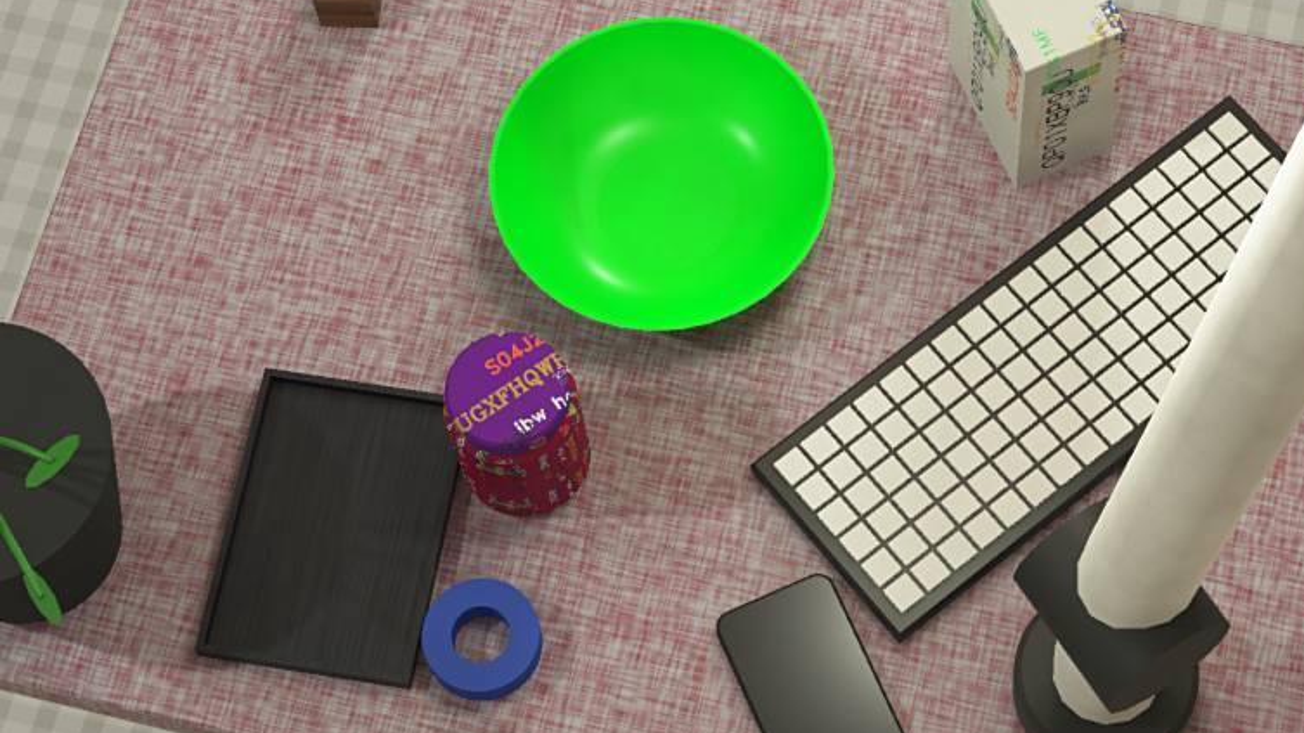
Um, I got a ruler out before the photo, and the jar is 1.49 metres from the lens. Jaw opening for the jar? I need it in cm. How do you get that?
Depth = 149.0 cm (given)
Edges: (455, 444), (578, 403)
Span in pixels = sqrt((578 - 455)^2 + (444 - 403)^2) = 130 px
Focal length: about 3380 px
True span = depth * span in pixels / focal length = 149.0 * 130 / 3380 = 5.7 cm
